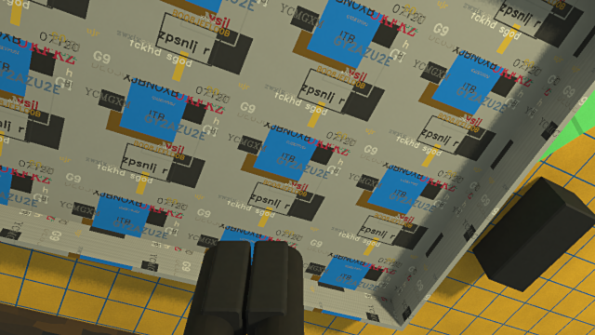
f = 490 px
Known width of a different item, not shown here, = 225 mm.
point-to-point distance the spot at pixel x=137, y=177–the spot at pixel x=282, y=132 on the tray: 71 mm.
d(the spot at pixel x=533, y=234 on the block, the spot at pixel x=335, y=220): 99 mm.
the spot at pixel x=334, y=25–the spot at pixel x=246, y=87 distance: 45 mm.
